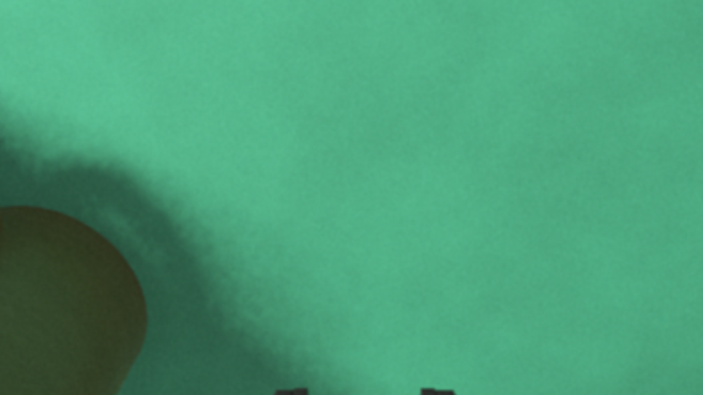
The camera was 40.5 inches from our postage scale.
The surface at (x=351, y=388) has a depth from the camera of 9.2 inches.
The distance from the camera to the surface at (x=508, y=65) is 7.6 inches.
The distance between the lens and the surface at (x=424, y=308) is 8.7 inches.
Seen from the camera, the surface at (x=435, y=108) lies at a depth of 7.8 inches.
